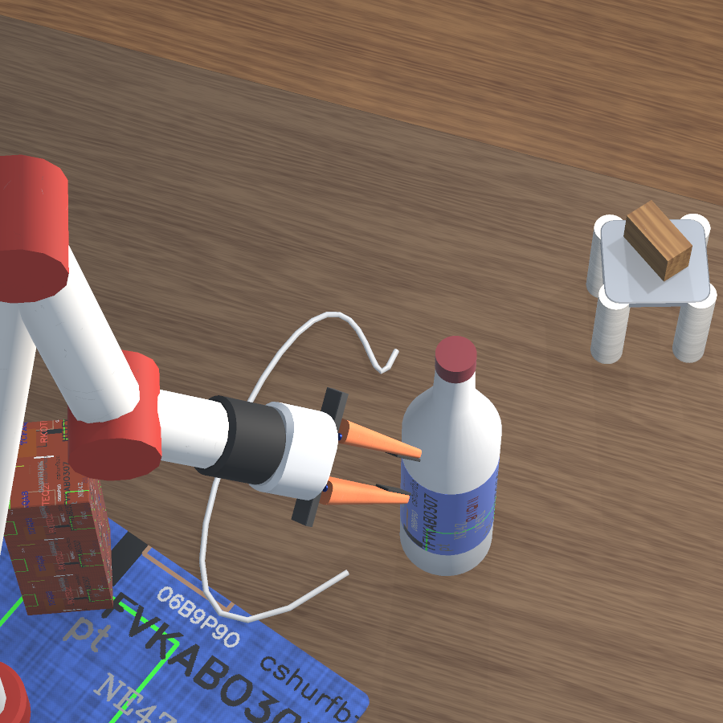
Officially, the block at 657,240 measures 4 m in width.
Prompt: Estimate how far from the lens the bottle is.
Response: approx. 188 centimetres

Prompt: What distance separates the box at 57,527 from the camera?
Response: approx. 188 centimetres

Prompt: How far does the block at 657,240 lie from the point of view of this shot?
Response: approx. 206 centimetres

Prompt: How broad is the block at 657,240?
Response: 4 m can't be right. It looks like about 4 centimetres.

